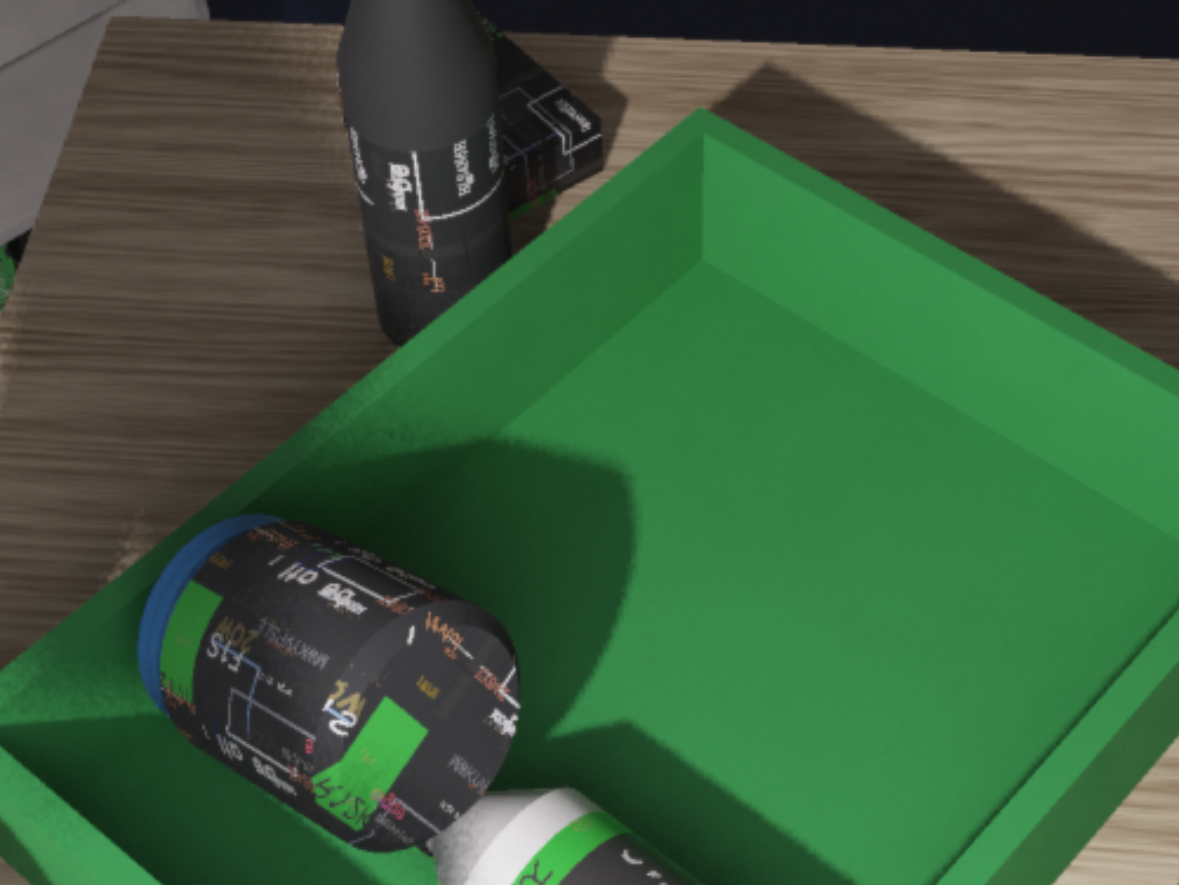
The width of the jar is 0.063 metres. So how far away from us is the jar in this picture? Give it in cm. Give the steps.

True span: about 6.3 cm, as given
Endpoints: (269, 791), (385, 560)
Apparent span = sqrt((385 - 269)^2 + (791 - 560)^2) = 258 px
Focal length: about 2200 px
Depth = focal length * true span / apparent span = 2200 * 6.3 / 258 = 53.7 cm
